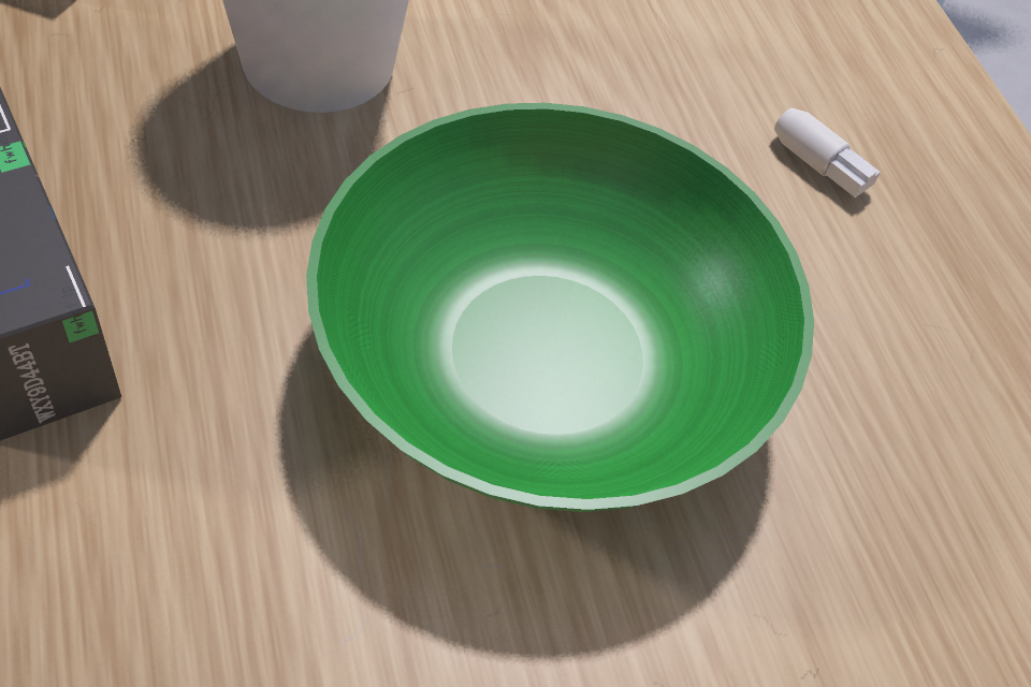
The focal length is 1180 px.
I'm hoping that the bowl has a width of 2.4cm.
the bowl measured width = 15cm
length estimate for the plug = 4.3cm
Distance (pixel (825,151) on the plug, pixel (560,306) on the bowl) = 12.4cm
